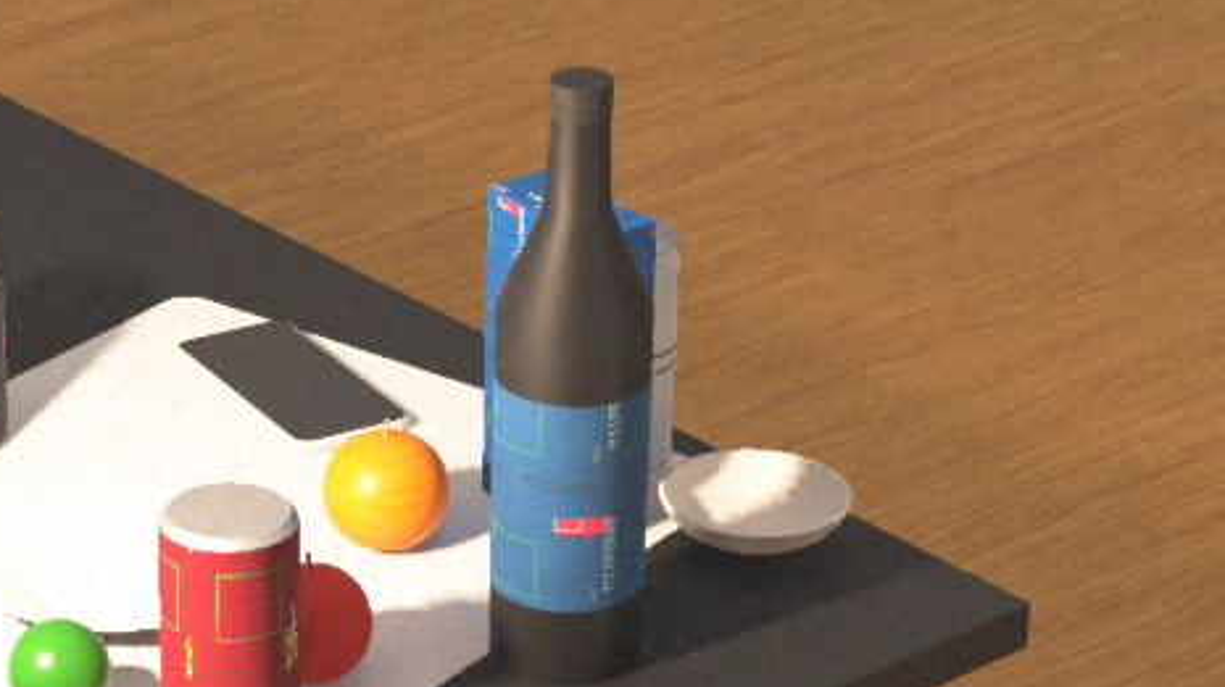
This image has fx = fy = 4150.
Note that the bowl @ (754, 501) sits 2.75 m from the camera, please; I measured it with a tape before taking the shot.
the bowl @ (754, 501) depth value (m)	2.75
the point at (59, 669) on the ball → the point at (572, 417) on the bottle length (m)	0.34
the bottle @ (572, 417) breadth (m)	0.09
